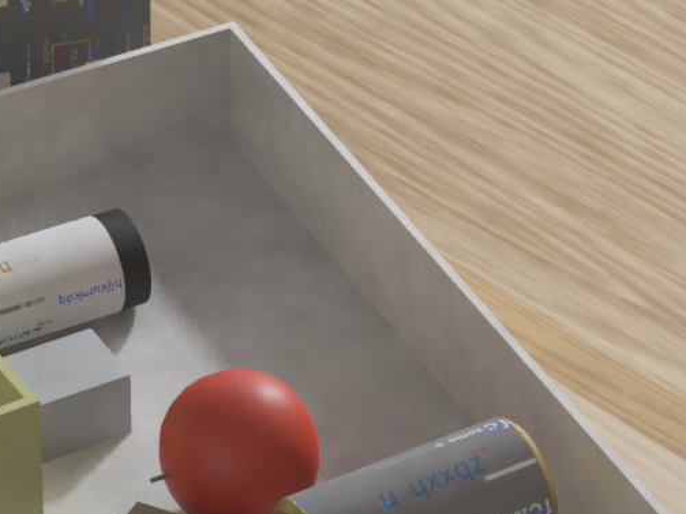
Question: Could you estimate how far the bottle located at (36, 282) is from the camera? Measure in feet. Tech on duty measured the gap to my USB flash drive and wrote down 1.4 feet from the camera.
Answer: 9.4

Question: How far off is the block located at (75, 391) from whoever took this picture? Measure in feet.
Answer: 9.2

